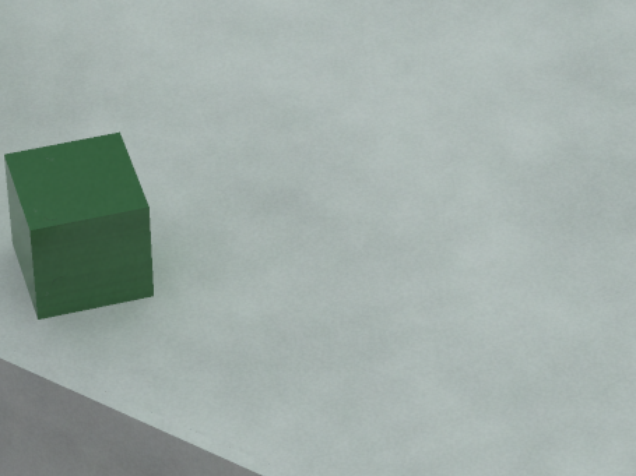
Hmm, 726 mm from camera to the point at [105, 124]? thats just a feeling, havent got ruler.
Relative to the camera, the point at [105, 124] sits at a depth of 810 mm.
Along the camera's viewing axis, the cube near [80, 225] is 733 mm out.
